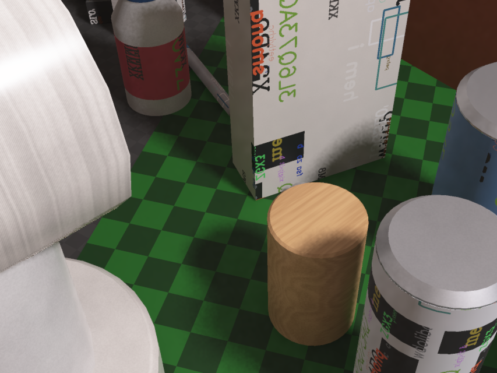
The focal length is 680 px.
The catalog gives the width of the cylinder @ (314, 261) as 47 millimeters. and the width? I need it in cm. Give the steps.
Physical size ≈ 4.7 cm, as given
There's nothing to calculate: the width is 4.7 cm.
